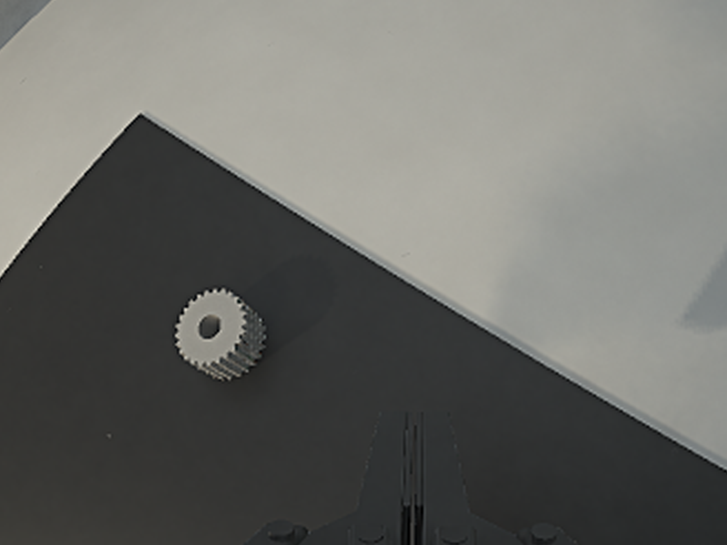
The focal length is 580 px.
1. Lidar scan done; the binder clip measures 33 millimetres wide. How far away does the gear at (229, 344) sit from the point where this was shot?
Roughly 209 millimetres.
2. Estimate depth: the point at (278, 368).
Maybe 219 millimetres.
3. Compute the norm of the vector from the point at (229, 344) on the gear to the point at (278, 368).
That's roughly 22 millimetres.
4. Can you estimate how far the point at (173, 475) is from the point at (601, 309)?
Roughly 173 millimetres in a straight line.
